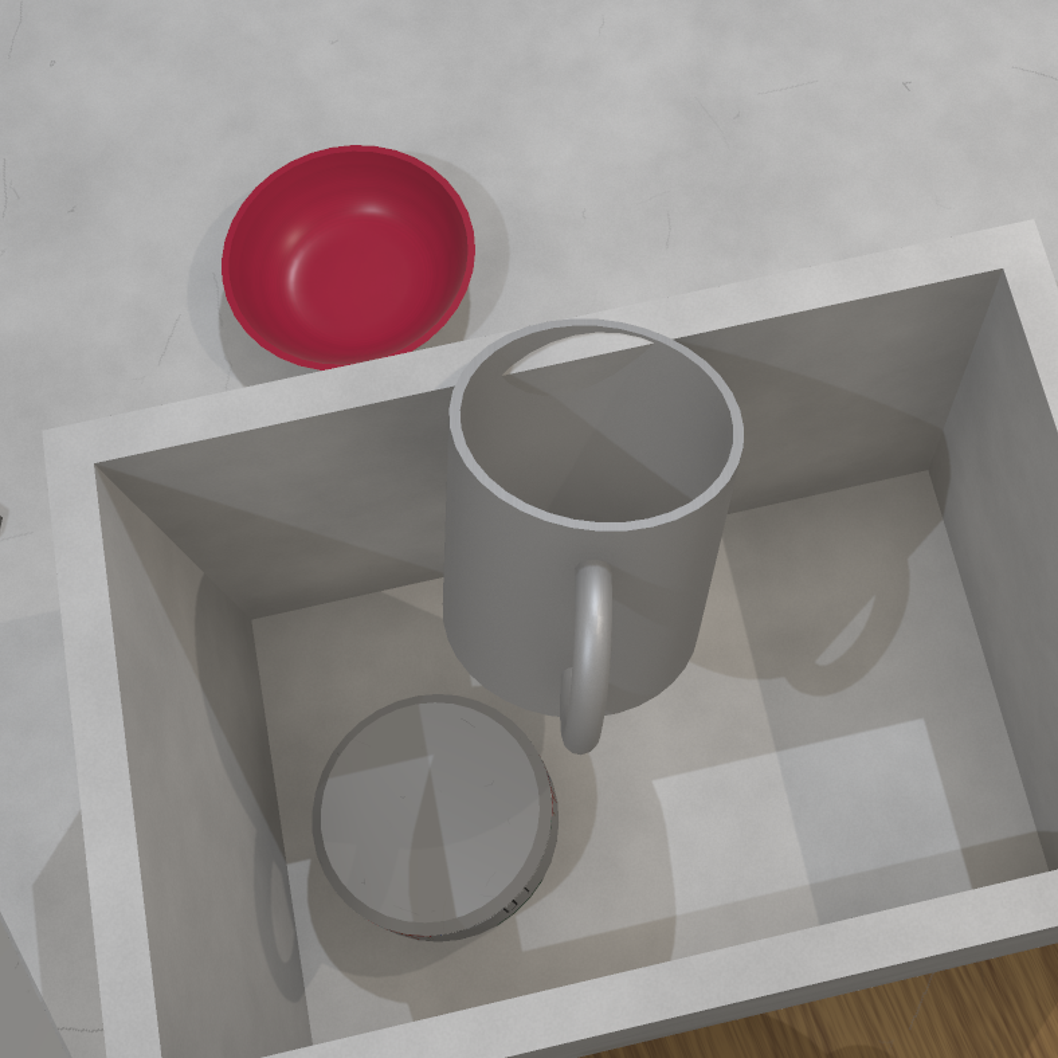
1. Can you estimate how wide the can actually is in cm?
The can: about 8.4 cm.
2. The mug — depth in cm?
I'd say 42.3 cm.
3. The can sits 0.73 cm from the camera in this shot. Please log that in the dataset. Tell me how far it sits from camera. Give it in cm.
About 55.1 cm, going by the photo. Is 0.73 cm a typo?
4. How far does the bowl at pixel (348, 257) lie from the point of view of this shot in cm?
Its depth is about 66.3 cm.
